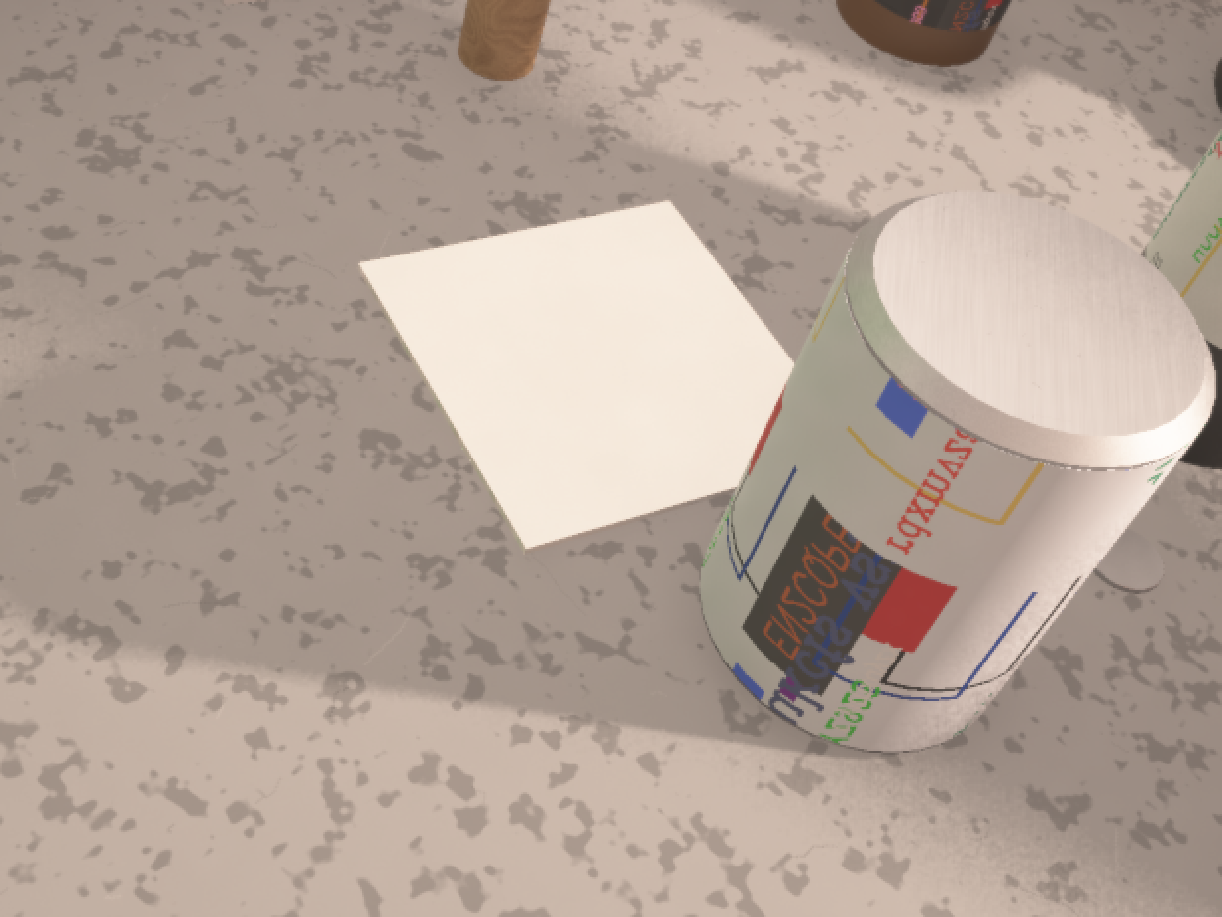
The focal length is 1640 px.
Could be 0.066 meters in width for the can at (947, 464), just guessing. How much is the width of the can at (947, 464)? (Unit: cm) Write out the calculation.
Depth: about 33.1 cm
Opposite edges: (797, 360), (1082, 581)
Size in the image = sqrt((1082 - 797)^2 + (581 - 360)^2) = 361 px
Real size = depth * size in the image / focal length = 33.1 * 361 / 1640 = 7.3 cm
